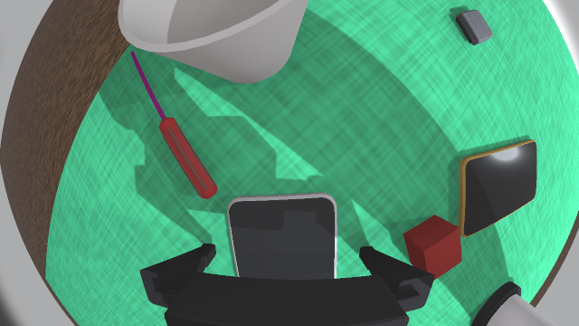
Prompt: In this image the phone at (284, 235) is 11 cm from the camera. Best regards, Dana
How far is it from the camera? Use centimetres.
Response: It's 11 cm.

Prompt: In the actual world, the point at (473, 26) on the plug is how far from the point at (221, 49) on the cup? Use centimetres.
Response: It comes to 17.7 cm.

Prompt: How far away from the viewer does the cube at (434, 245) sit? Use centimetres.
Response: The depth is 8.8 cm.

